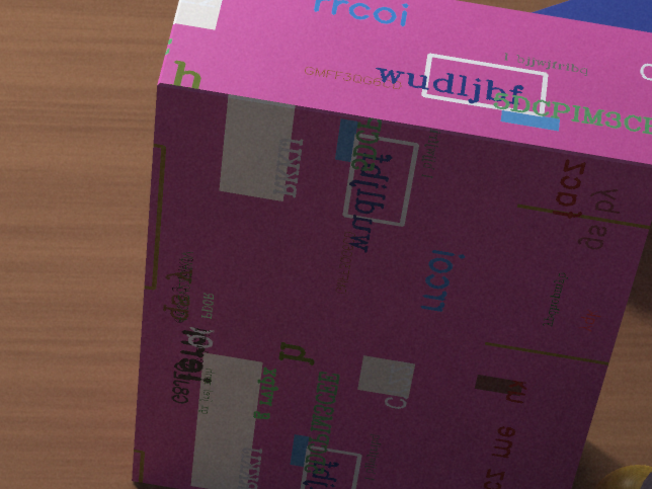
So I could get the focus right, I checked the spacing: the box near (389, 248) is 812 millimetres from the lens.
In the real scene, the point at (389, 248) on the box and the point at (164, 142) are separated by 86 millimetres, point to point.
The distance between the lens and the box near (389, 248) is 812 millimetres.
